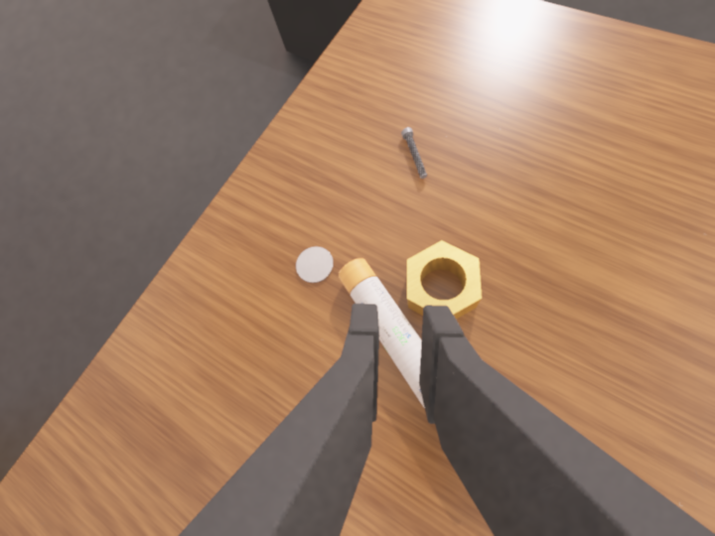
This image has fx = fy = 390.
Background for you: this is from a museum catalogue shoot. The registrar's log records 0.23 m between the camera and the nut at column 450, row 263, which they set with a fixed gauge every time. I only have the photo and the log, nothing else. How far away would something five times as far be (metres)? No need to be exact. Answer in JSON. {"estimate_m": 1.15}
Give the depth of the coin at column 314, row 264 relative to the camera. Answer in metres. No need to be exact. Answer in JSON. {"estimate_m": 0.26}
